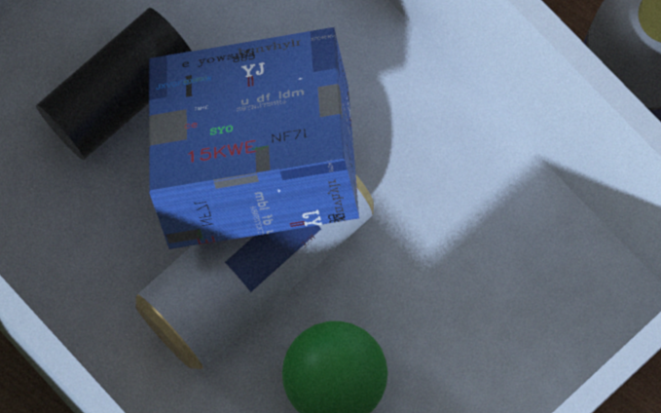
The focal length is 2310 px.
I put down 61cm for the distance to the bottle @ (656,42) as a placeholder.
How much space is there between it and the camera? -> 116cm
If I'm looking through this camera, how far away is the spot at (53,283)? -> 128cm
